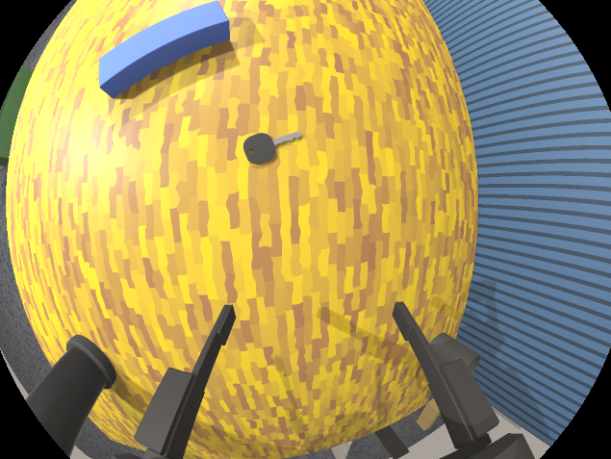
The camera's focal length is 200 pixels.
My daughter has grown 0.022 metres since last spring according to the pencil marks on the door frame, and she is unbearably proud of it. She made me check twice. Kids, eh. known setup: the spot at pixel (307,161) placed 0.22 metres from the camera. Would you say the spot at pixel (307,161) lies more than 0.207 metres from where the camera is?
yes
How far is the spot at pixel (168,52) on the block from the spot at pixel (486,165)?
about 0.746 metres
